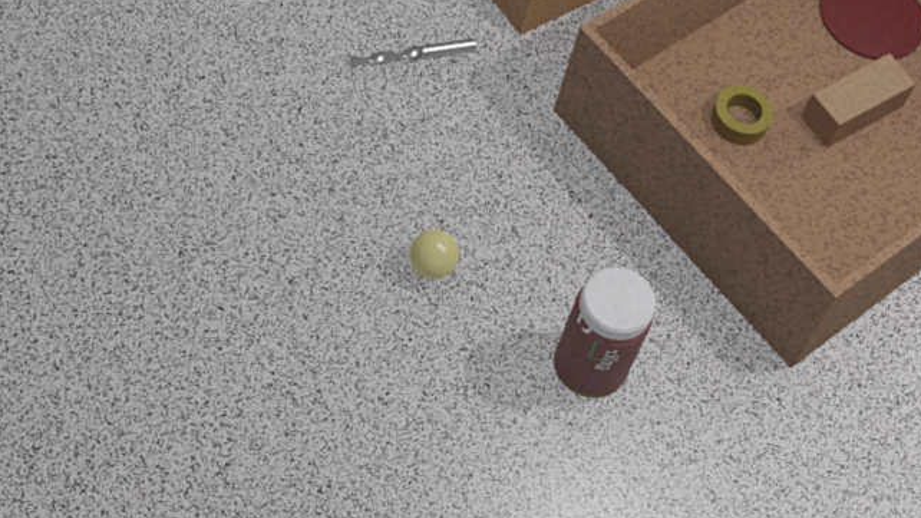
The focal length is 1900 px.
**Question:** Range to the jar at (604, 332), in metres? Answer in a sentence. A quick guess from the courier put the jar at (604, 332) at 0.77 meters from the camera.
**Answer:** The range from the camera to the jar at (604, 332) is 1.39 meters.

